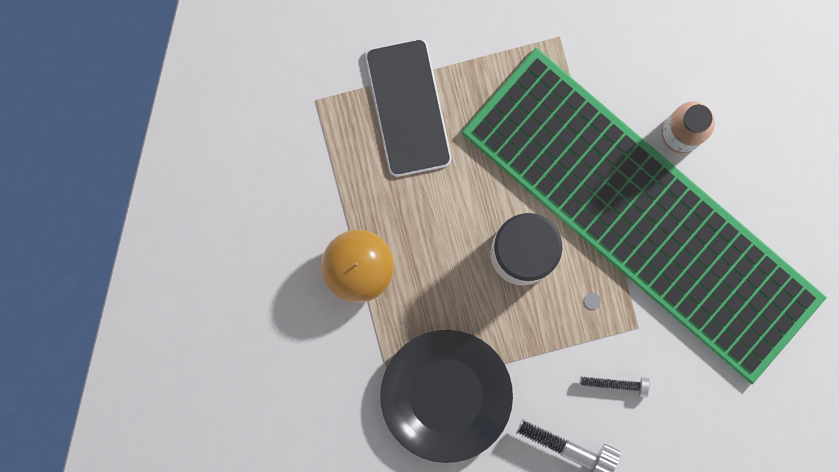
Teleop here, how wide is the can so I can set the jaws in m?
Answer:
0.08 metres
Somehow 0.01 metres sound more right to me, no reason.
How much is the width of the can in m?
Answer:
0.08 metres
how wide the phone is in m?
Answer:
0.07 metres
